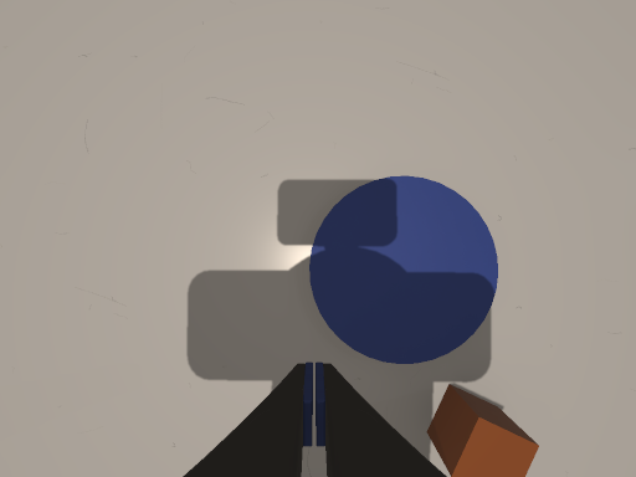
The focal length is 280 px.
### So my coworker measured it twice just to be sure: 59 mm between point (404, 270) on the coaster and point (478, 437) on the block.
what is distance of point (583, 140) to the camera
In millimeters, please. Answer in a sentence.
It's 113 mm away.

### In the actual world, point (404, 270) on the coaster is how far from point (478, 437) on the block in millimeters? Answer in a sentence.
No need to estimate: it's 59 mm.

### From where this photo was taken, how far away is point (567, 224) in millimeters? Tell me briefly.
113 mm.

